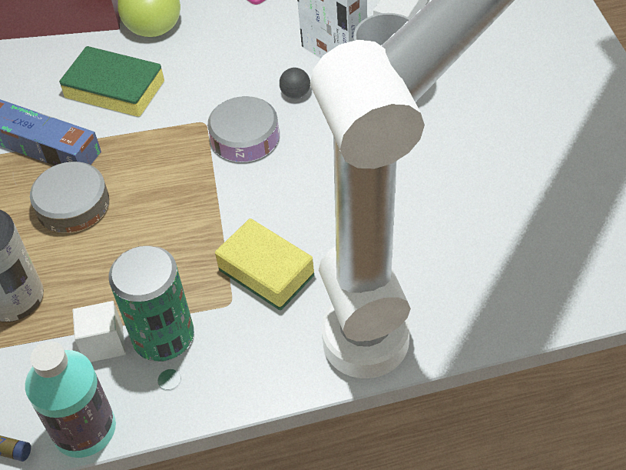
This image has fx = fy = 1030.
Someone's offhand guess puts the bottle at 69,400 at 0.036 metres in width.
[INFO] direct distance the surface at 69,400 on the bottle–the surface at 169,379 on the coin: 0.142 metres
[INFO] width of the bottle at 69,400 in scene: 0.061 metres
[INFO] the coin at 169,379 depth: 1.058 metres
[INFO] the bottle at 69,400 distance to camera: 0.932 metres
